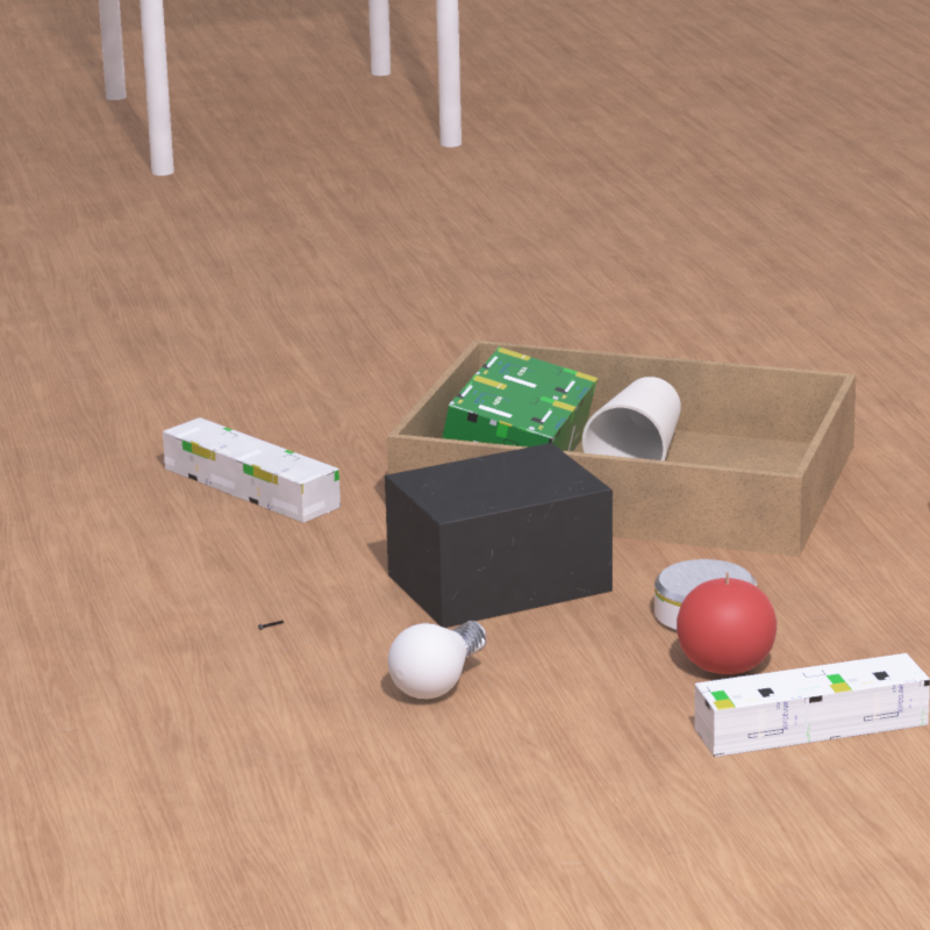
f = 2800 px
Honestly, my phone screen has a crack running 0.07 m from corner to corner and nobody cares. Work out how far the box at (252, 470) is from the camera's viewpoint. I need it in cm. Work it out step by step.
Real span ≈ 5.9 cm
Edge pixels: (240, 498), (262, 440)
Span in the image = sqrt((262 - 240)^2 + (498 - 440)^2) = 62 px
Depth = focal length * real span / span in the image = 2800 * 5.9 / 62 = 266.5 cm
